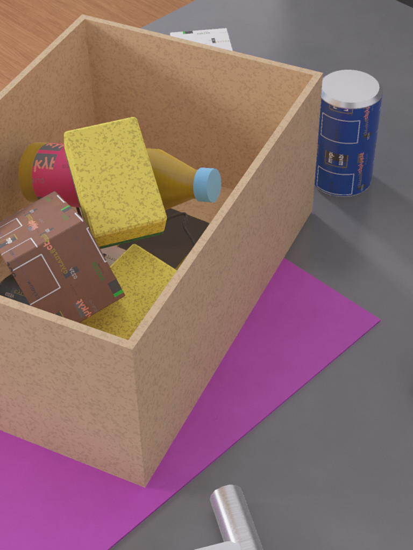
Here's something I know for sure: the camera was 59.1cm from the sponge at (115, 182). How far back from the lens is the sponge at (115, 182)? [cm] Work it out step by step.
Depth = 59.1 cm (your figure)
So the depth is 59.1 cm.
